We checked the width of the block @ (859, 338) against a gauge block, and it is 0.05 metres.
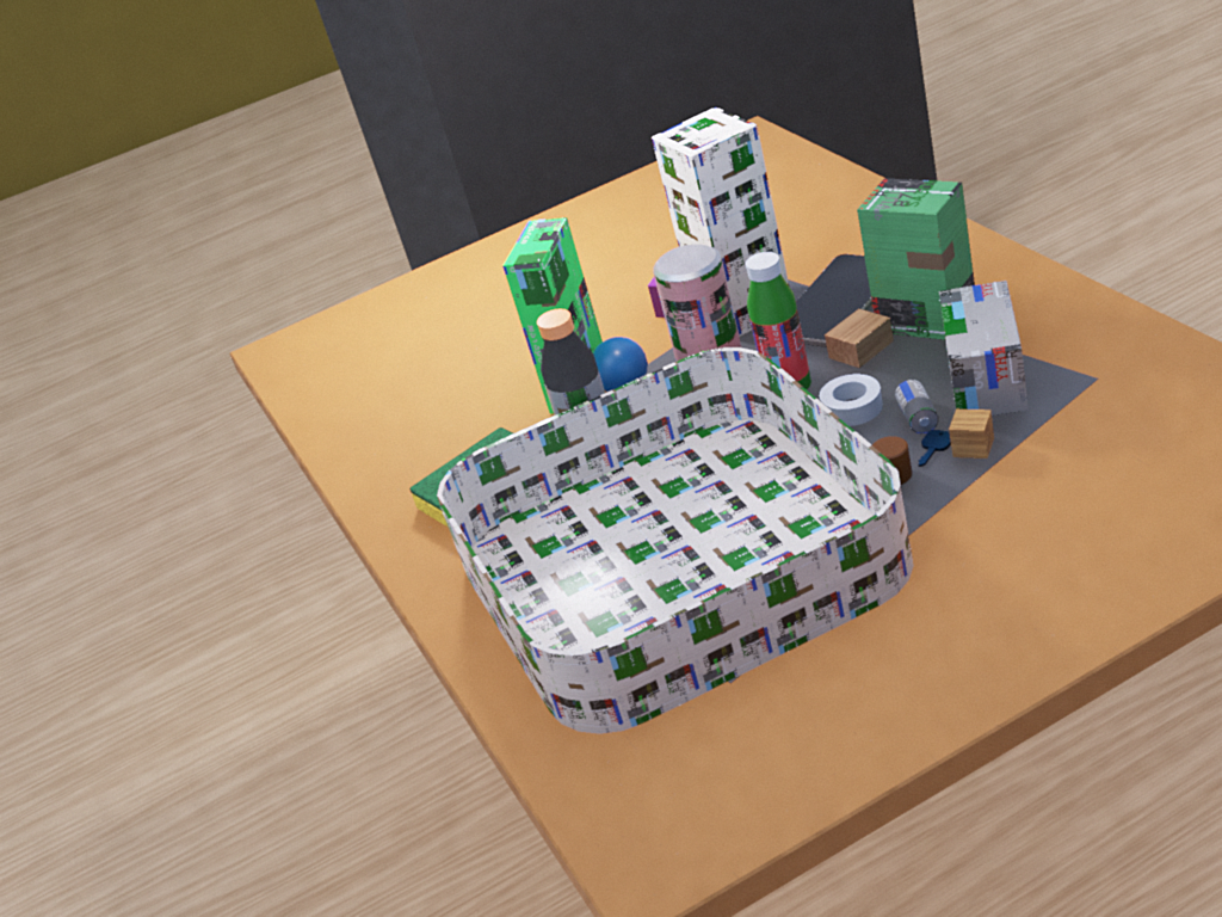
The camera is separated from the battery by 1.49 metres.
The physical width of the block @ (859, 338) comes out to 0.05 metres.
